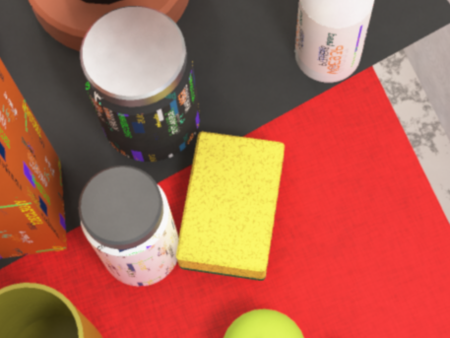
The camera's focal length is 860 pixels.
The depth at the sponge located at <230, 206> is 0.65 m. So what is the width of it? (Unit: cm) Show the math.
Depth ≈ 65.0 cm (your figure)
Edge pixels: (186, 199), (275, 212)
Size in pixels = √((275 - 186)² + (212 - 199)²) = 90 px
True size = depth × size in pixels / focal length = 65.0 × 90 / 860 = 6.8 cm
